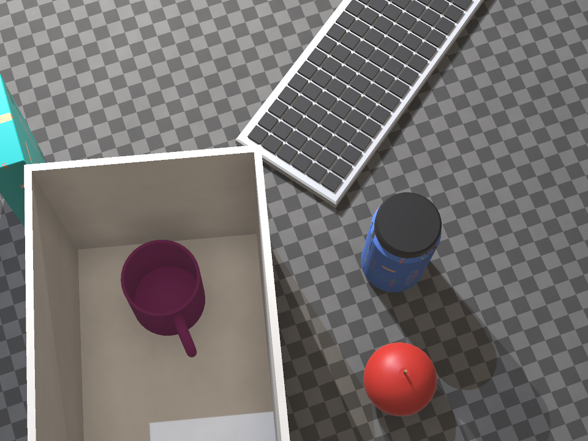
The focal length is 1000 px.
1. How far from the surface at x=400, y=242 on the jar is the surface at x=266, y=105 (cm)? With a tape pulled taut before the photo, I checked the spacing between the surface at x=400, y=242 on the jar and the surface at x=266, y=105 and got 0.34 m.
34cm
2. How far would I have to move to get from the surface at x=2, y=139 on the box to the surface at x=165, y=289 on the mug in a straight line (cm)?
approx. 31.5cm
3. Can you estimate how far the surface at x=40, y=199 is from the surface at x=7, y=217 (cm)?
approx. 27.9cm
